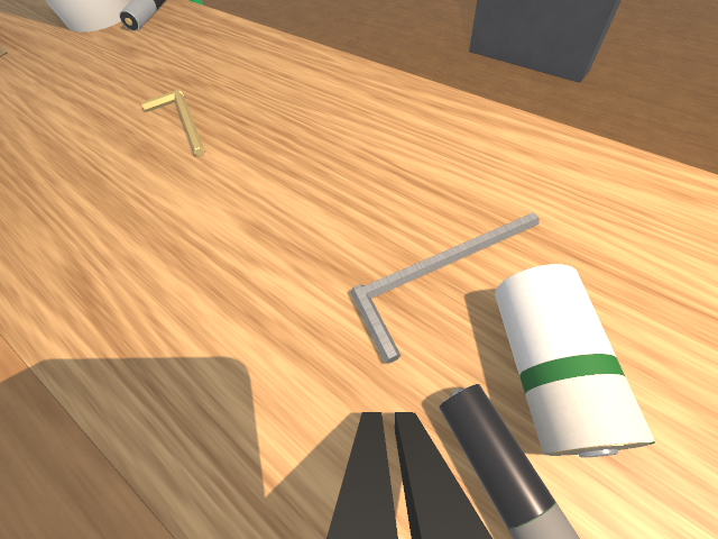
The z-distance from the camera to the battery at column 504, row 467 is 9 cm.
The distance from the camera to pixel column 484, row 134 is 18 cm.
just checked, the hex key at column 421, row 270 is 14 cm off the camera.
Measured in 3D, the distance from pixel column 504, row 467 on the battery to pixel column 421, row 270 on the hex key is 7 cm.
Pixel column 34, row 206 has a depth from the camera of 19 cm.
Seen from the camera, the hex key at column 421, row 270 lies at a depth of 14 cm.
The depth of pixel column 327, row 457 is 11 cm.
